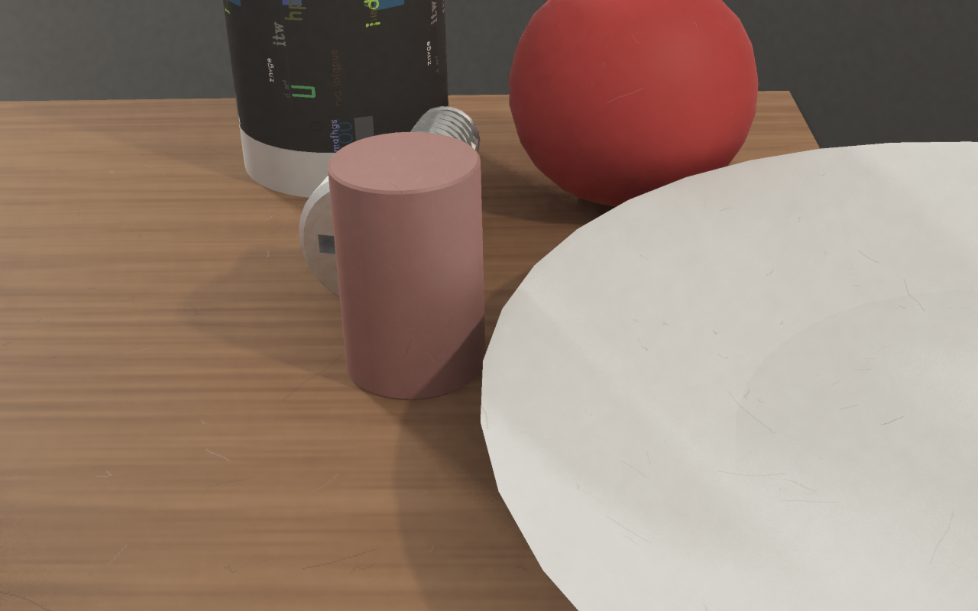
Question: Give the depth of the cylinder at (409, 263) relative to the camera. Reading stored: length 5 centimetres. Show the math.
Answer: True span ≈ 5.0 cm, as given
Edge pixels: (402, 132), (413, 399)
Apparent span = √((413 − 402)² + (399 − 132)²) = 267 px
Focal length ≈ 1250 px
Distance = focal length × true span ÷ apparent span = 1250 × 5.0 ÷ 267 = 23.4 cm
